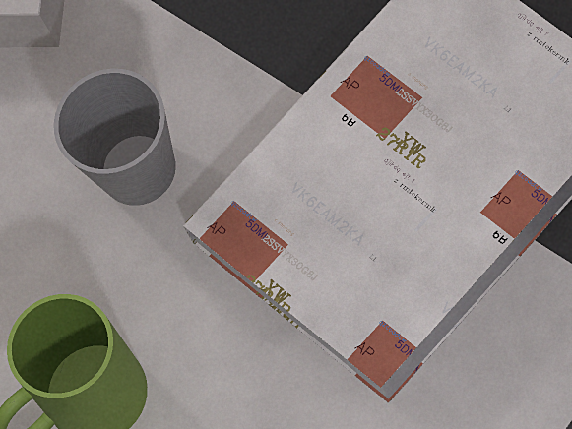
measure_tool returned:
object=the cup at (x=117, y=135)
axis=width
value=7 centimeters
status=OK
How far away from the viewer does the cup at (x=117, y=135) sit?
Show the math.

Actual span = 7.0 cm (as stated)
Endpoints: (60, 150), (167, 127)
Apparent span = sqrt((167 - 60)^2 + (150 - 127)^2) = 109 px
Focal length ≈ 2940 px
Distance = focal length * actual span / apparent span = 2940 * 7.0 / 109 = 188.8 cm
